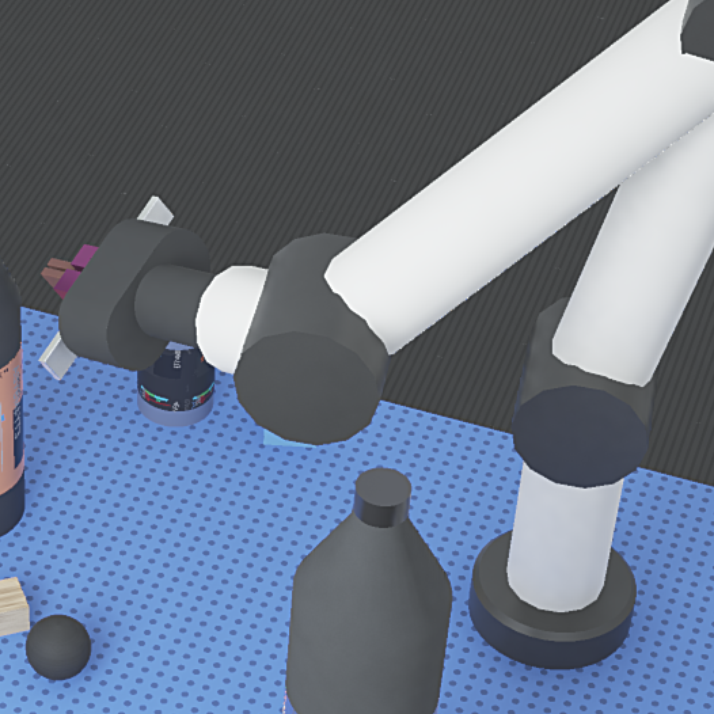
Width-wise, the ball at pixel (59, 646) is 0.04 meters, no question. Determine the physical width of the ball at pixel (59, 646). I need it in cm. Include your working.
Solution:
Real span: about 4.0 cm (given)
Answer: 4.0 cm
